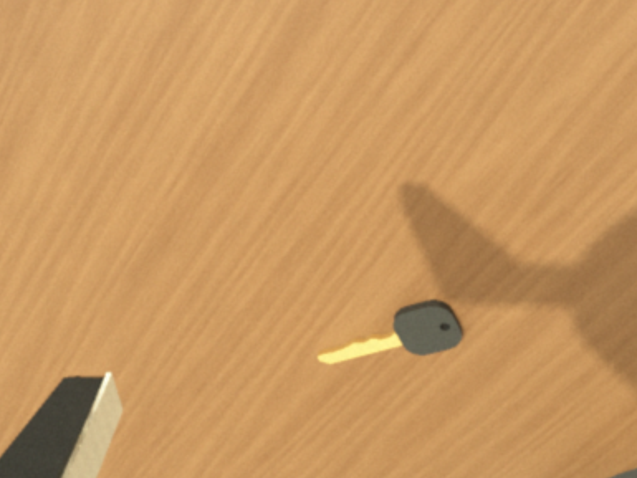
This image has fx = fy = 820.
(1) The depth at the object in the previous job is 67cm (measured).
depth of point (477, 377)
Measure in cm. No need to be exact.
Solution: 32cm.
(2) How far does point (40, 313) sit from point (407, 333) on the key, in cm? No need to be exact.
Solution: 14cm.
